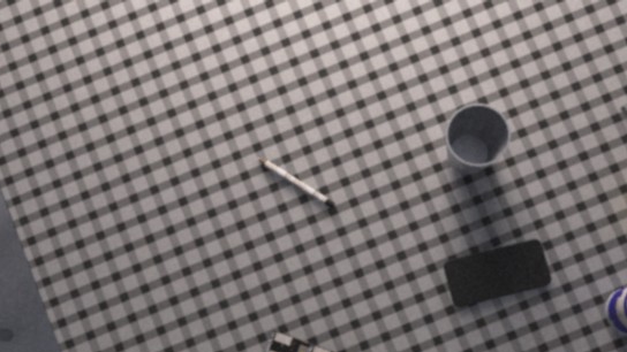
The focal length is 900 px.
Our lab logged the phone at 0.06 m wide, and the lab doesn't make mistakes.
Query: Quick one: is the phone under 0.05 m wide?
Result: No
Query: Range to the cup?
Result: About 1.17 m
